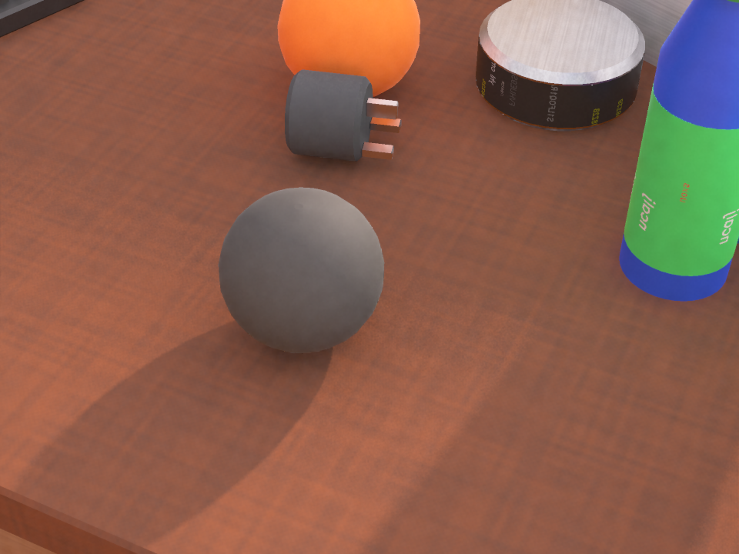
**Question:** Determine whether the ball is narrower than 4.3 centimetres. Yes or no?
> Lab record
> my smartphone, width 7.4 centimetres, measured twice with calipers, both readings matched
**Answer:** no

